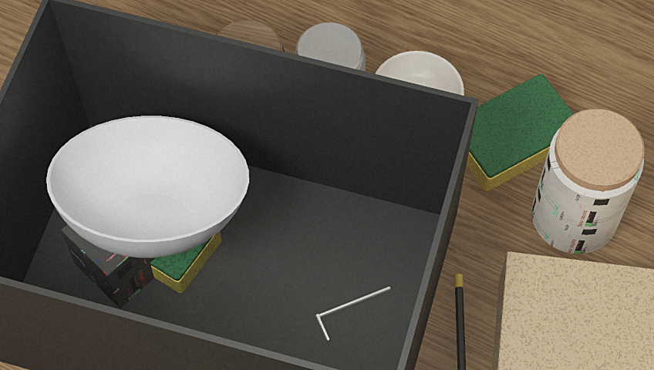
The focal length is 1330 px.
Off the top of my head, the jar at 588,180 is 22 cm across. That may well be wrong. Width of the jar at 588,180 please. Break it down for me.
Distance: about 117.6 cm
Edges: (545, 164), (629, 197)
Span in the image = sqrt((629 - 545)^2 + (197 - 164)^2) = 90 px
Real span = distance * span in the image / focal length = 117.6 * 90 / 1330 = 8.0 cm
